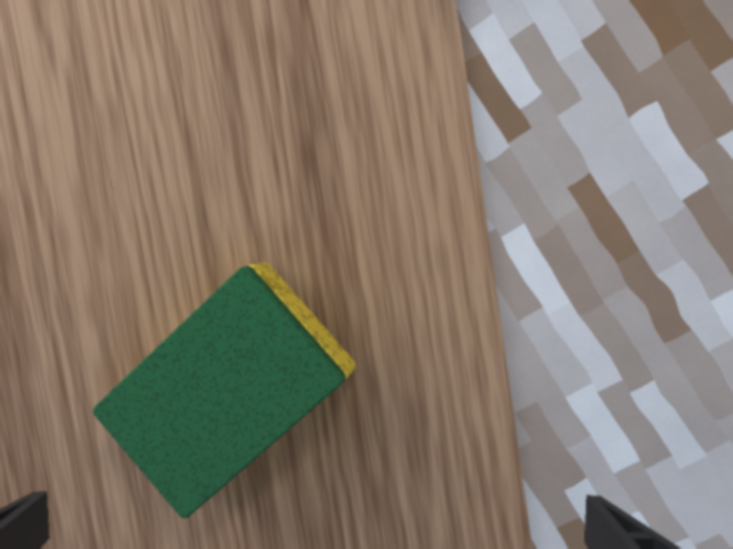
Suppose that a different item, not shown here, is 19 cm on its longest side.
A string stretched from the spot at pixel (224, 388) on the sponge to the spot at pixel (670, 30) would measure 20.7 cm.
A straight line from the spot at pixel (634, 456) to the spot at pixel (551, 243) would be 8.7 cm long.
